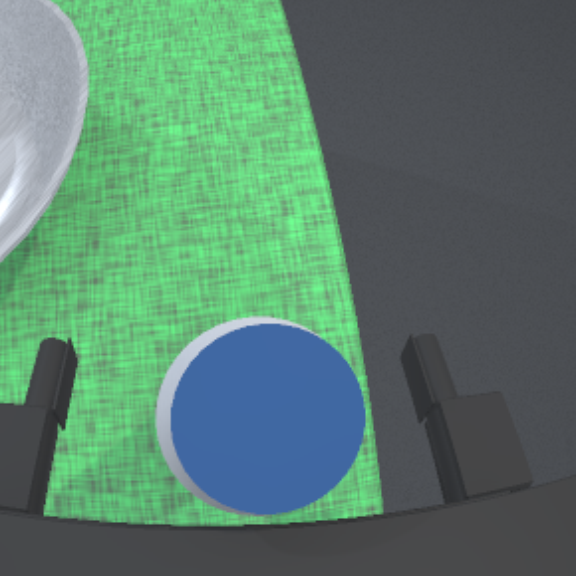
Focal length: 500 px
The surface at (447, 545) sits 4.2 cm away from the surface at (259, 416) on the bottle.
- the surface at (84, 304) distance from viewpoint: 18.5 cm
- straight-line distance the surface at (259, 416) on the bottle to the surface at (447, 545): 4.2 cm
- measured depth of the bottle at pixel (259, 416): 7.5 cm
